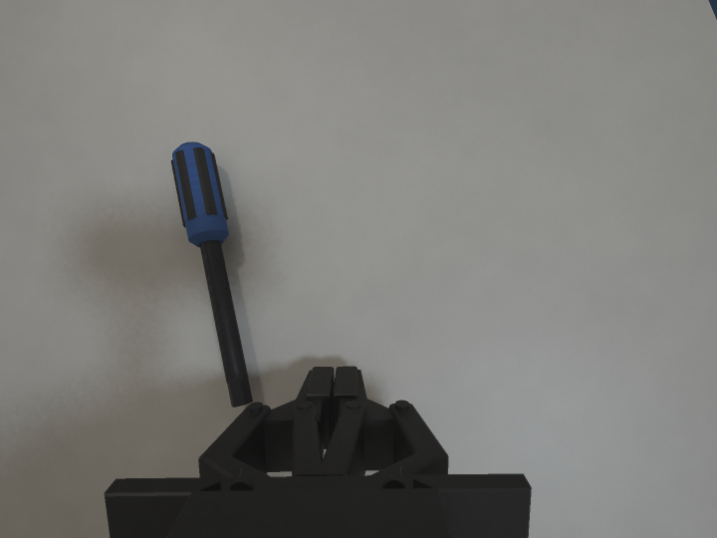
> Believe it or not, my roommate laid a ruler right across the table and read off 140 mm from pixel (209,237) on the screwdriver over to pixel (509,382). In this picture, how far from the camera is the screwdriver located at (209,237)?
Around 186 mm.
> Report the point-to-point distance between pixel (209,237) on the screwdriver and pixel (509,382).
140 mm.
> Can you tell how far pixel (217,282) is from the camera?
Around 184 mm.
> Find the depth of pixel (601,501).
Around 177 mm.
